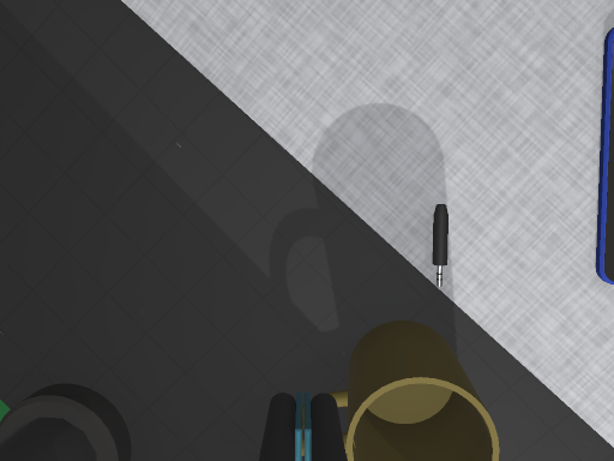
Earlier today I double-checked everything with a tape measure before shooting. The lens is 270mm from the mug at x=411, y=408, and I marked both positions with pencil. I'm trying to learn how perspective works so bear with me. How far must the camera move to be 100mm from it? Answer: Going by the figure you gave, it's 170mm.
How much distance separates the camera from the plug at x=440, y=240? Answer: The distance from the camera to the plug at x=440, y=240 is 253mm.
